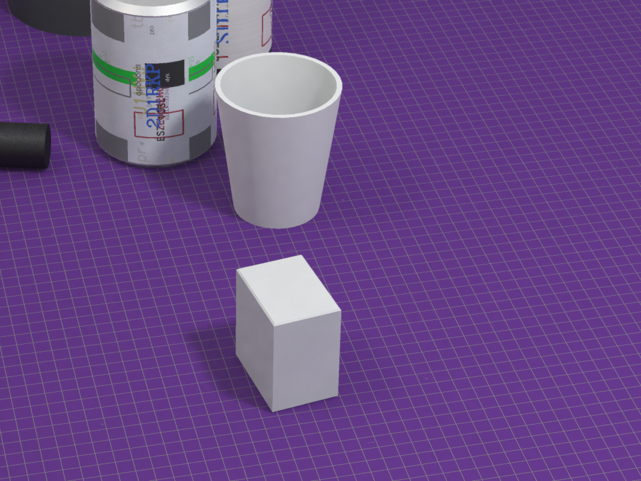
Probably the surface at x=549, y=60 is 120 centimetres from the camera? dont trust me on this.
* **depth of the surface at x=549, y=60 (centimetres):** 139.8
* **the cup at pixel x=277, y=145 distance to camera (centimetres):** 118.7
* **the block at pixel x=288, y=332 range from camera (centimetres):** 106.7
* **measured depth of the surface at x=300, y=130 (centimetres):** 118.3
